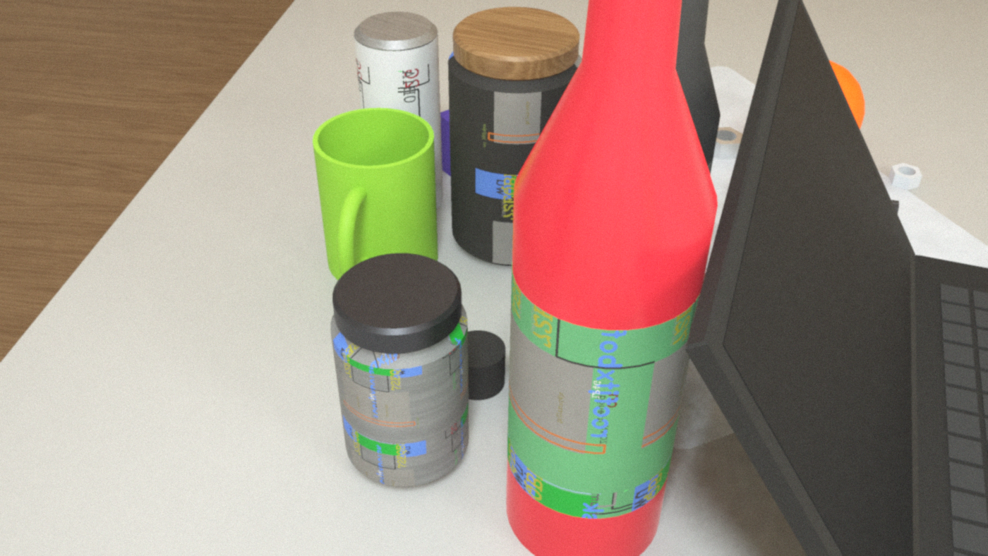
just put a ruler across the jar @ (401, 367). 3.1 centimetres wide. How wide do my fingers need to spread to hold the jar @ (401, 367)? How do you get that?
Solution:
Real size ≈ 3.1 cm (as stated)
No estimate is needed, so the answer is 3.1 cm.
